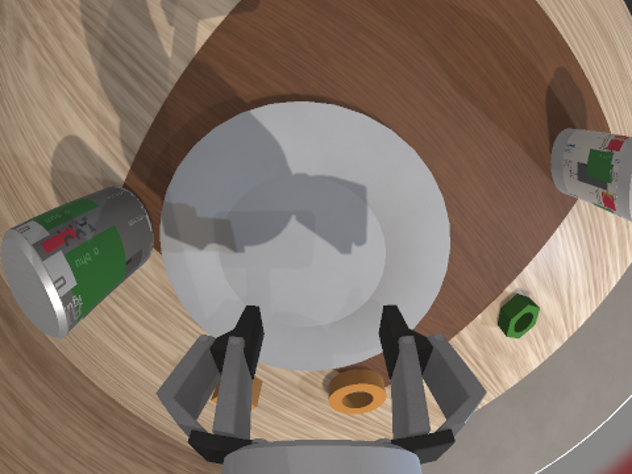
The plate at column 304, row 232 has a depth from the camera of 7.2 in.
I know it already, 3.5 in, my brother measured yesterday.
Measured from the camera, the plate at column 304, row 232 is 3.5 in away.
